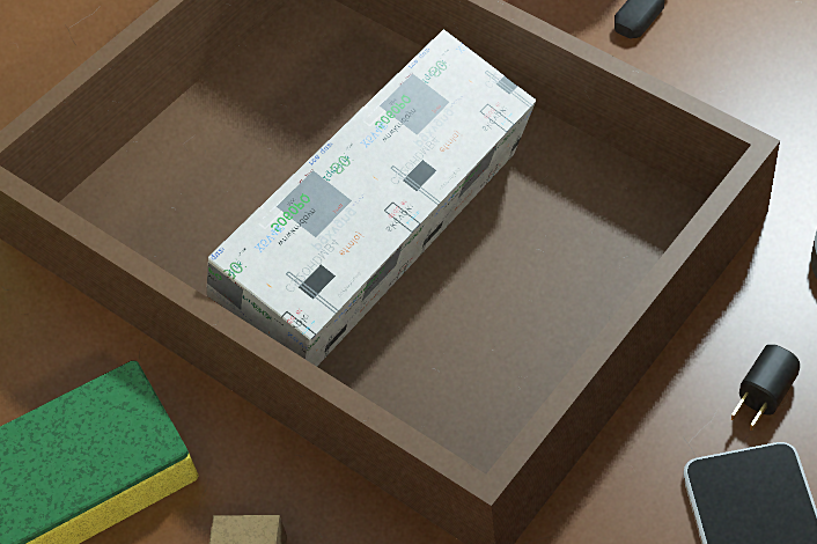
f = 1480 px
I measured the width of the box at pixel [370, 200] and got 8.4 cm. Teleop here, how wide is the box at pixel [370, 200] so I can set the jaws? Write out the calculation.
Real size = 8.4 cm (from the question)
Answer: 8.4 cm
